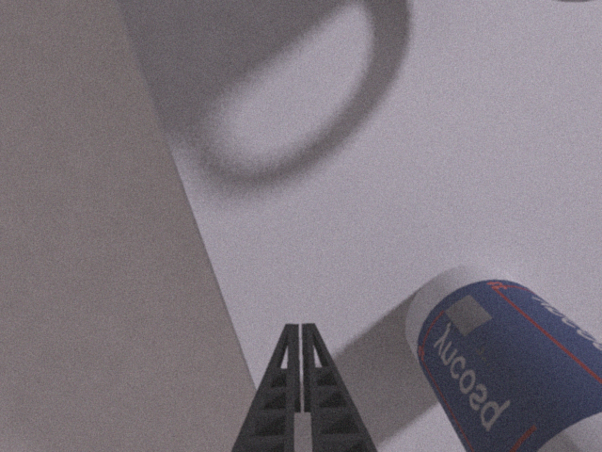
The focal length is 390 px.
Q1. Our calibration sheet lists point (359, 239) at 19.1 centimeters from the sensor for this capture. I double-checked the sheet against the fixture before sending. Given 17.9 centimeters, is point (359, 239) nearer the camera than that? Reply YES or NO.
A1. NO

